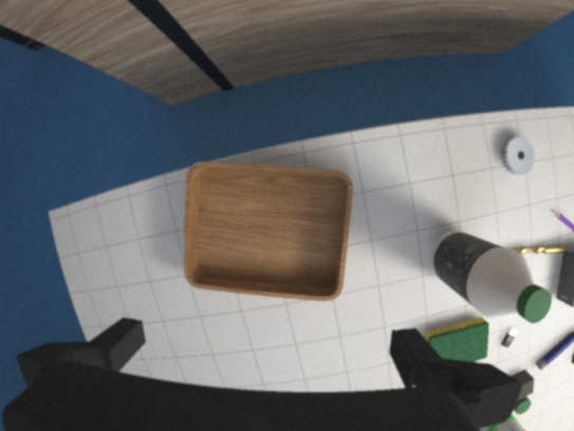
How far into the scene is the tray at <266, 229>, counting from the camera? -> 15 inches
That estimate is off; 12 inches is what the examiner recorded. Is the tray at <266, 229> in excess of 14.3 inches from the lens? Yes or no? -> No
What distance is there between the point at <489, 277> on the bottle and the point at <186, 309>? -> 11.4 inches
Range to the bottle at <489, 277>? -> 7.5 inches
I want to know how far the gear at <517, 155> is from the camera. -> 10.5 inches
